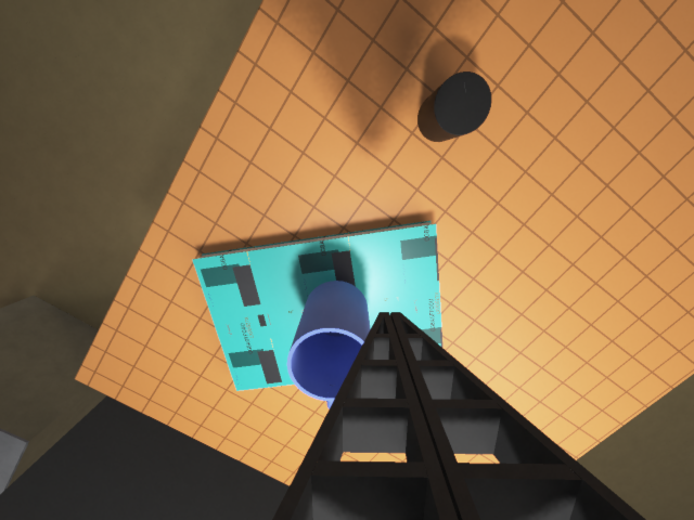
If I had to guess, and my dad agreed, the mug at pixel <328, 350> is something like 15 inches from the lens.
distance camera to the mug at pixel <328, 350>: 10.9 inches.
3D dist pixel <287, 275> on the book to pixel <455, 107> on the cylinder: 8.1 inches.
